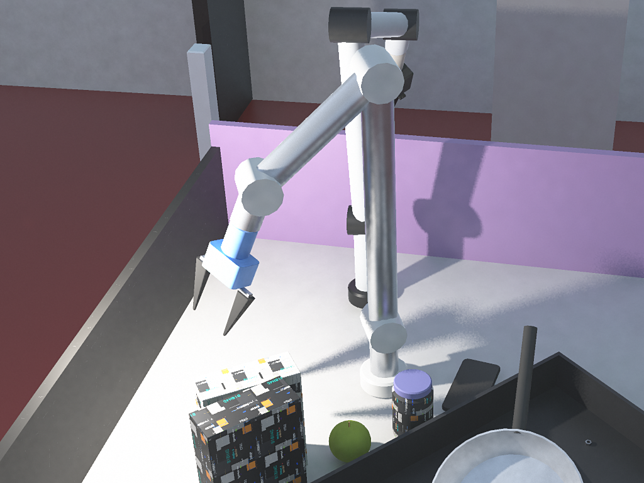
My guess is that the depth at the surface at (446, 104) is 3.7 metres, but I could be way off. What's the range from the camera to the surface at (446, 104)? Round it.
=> 4.4 metres
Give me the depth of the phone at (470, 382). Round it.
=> 2 metres
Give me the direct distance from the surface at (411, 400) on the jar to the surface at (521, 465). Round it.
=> 0.2 metres
